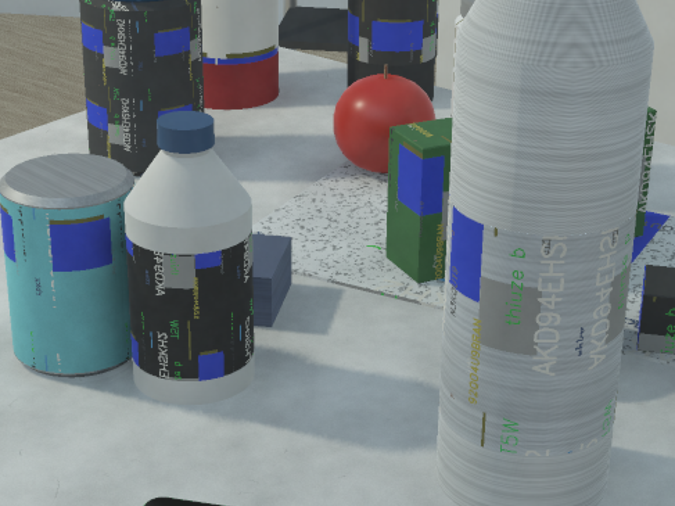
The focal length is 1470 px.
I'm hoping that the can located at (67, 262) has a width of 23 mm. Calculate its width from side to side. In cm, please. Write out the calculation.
Distance from the camera: about 81.5 cm
Endpoints: (6, 265), (126, 265)
Size in the image = 126 - 6 = 120 px
True size = distance from the camera * size in the image / focal length = 81.5 * 120 / 1470 = 6.7 cm
